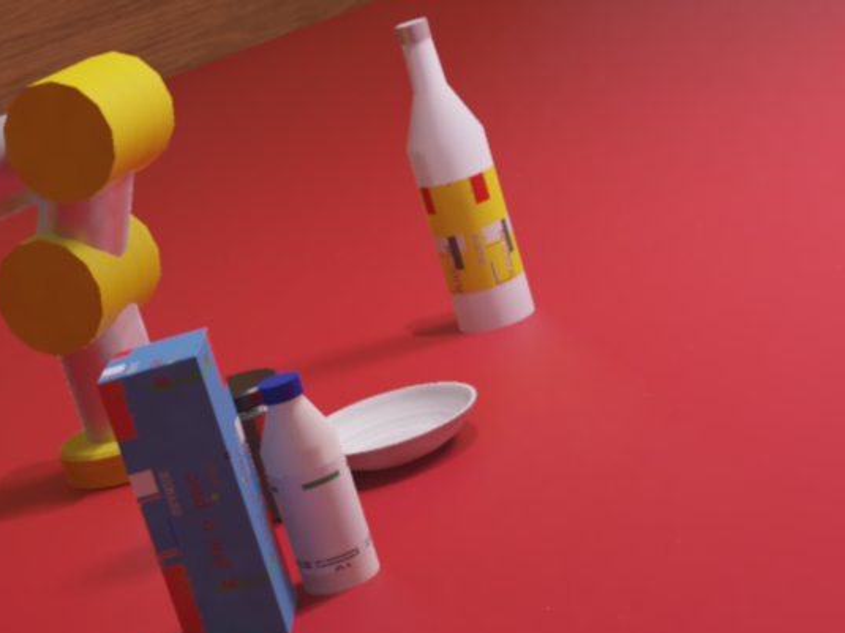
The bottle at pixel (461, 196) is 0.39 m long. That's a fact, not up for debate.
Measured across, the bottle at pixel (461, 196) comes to 0.09 m.
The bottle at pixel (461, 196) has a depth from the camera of 2.48 m.
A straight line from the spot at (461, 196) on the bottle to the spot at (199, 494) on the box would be 0.88 m long.
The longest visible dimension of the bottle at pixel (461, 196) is 0.39 m.
